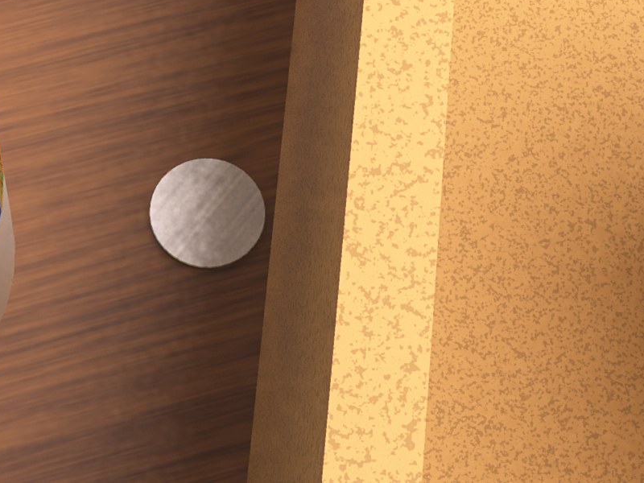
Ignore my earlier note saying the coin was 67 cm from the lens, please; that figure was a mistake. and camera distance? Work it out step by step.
True span ≈ 2.4 cm
Edges: (149, 214), (265, 214)
Span in pixels = 265 − 149 = 116 px
Focal length ≈ 1810 px
Depth = focal length × true span / span in pixels = 1810 × 2.4 / 116 = 37.4 cm
